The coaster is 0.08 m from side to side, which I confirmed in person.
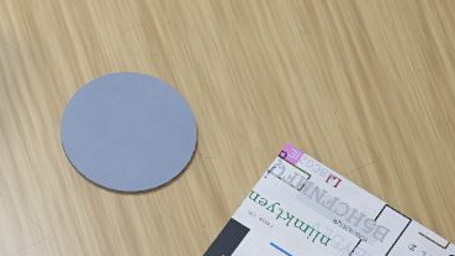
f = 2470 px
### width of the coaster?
0.08 m, going by the figure you gave.

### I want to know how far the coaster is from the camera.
The depth is 1.45 m.

